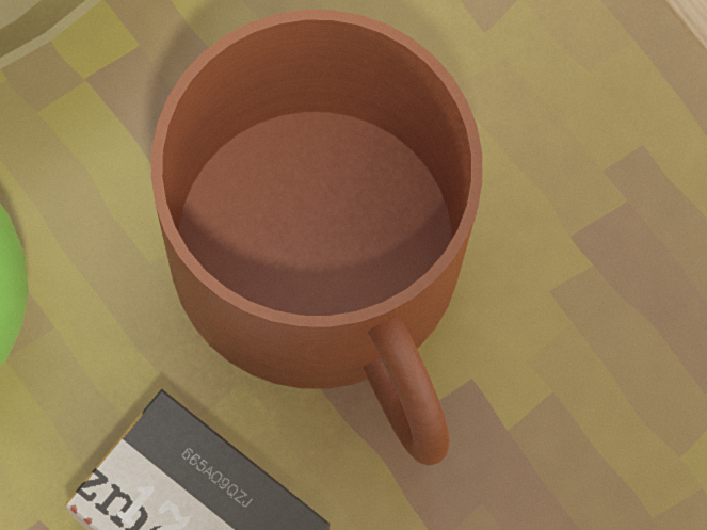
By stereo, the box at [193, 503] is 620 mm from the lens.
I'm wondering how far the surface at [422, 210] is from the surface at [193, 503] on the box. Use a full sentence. The vector from the surface at [193, 503] on the box to the surface at [422, 210] has a length of 117 mm.
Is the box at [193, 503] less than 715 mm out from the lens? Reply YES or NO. YES
